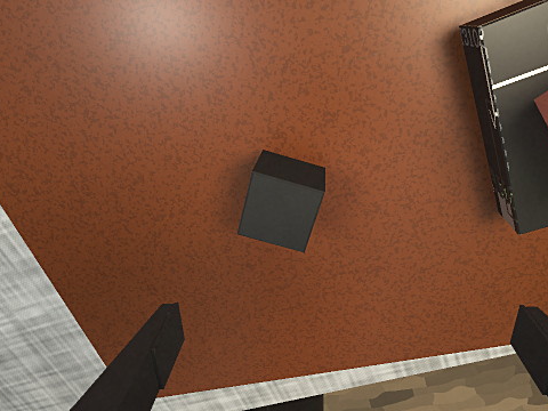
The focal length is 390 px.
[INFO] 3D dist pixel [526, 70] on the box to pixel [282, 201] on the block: 5.2 in.
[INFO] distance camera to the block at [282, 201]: 8.2 in.
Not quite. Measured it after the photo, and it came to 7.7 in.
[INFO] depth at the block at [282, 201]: 7.7 in.
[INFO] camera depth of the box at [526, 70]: 6.4 in.
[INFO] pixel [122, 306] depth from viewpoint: 11.3 in.
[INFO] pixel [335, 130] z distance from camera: 8.4 in.
